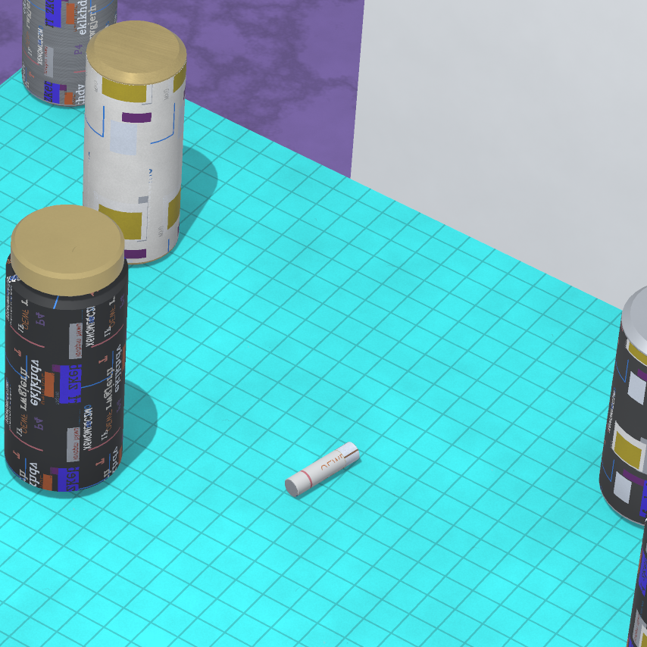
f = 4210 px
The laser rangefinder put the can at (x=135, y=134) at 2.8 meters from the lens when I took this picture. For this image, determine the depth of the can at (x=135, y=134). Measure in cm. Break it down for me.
Distance = 280.0 cm (from the question)
No estimate is needed, so the answer is 280.0 cm.
